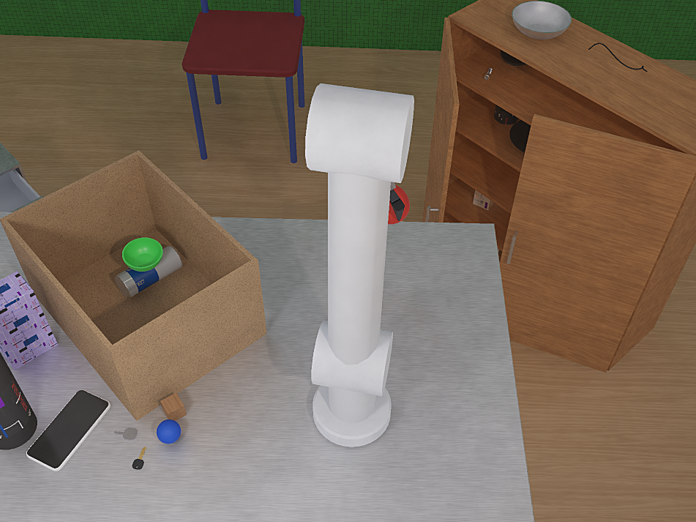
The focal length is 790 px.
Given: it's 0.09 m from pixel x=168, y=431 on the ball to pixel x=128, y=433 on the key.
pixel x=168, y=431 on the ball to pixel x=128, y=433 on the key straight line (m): 0.09
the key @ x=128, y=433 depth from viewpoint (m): 1.42
